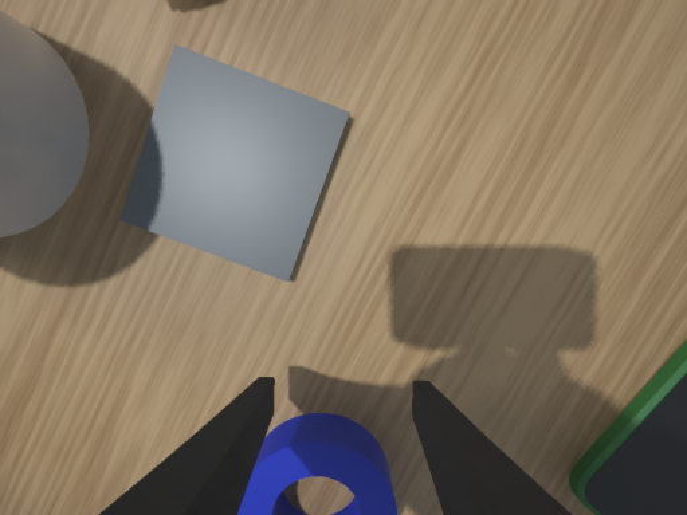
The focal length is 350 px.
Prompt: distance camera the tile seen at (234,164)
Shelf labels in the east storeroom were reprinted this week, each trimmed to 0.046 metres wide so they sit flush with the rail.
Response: 0.126 metres.

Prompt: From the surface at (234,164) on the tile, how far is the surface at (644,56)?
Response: 0.155 metres.

